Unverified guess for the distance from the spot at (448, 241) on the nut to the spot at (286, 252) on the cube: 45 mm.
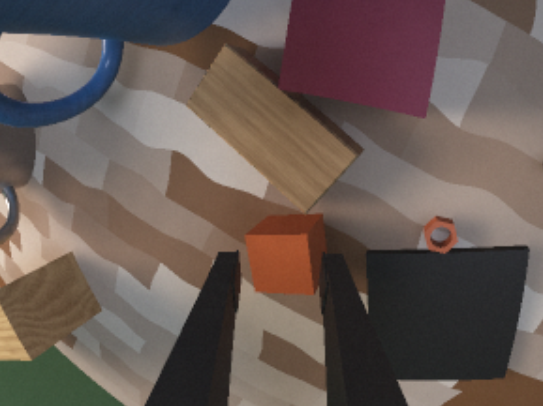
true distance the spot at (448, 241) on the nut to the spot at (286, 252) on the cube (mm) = 66
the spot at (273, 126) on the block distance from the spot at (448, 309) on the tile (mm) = 108
